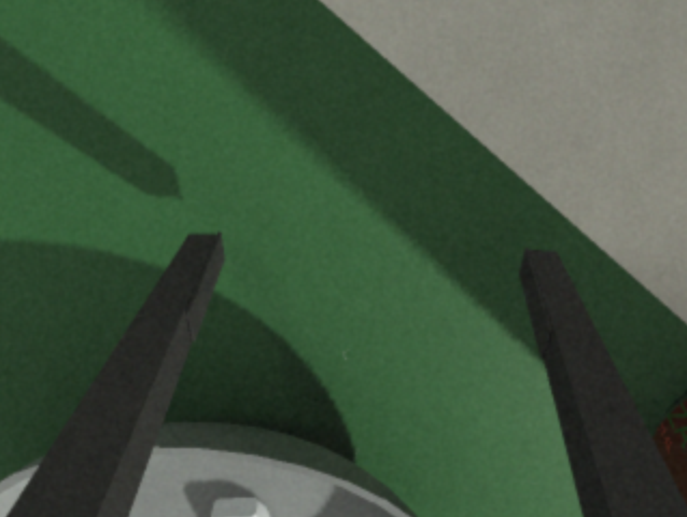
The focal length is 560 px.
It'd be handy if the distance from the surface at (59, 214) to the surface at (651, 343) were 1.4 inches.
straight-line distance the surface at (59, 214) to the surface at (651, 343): 6.1 inches
